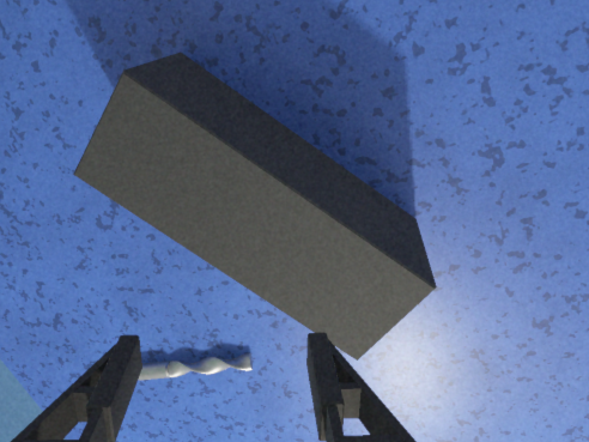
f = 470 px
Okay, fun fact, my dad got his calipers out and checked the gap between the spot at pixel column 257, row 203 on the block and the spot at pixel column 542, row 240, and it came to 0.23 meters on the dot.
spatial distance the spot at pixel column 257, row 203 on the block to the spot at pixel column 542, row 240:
0.23 meters
